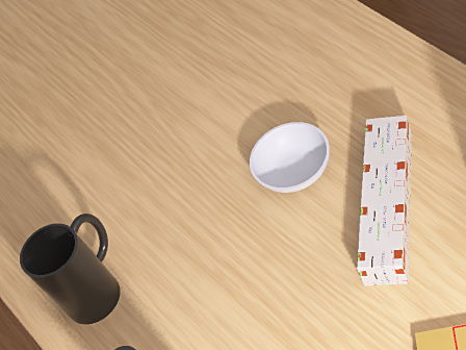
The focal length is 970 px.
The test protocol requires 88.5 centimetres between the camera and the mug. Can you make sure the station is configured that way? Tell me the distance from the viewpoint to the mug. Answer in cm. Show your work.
Real span ~ 12.2 cm
Endpoints: (43, 227), (117, 301)
Span in the image = sqrt((117 - 43)**2 + (301 - 227)**2) = 105 px
Distance from the camera = focal length * real span / span in the image = 970 * 12.2 / 105 = 112.7 cm
